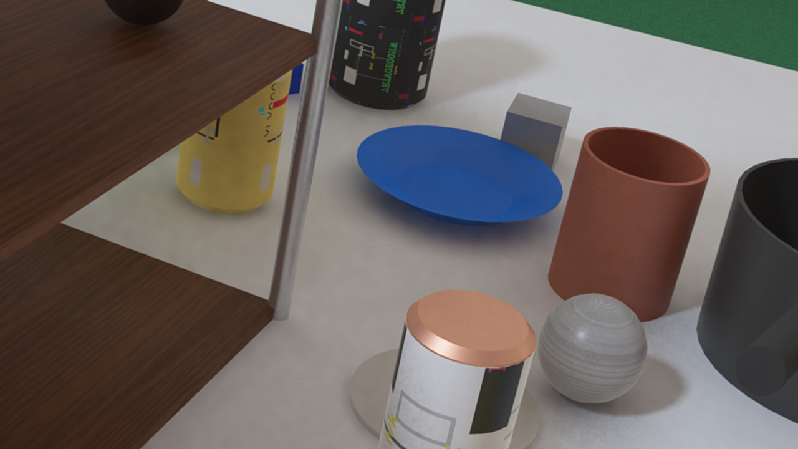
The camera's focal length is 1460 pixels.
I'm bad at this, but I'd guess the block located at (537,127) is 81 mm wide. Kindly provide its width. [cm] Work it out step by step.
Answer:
Depth ≈ 102.7 cm
Edges: (504, 123), (563, 139)
Size in pixels = √((563 − 504)² + (139 − 123)²) = 61 px
Actual size = depth × size in pixels / focal length = 102.7 × 61 / 1460 = 4.3 cm
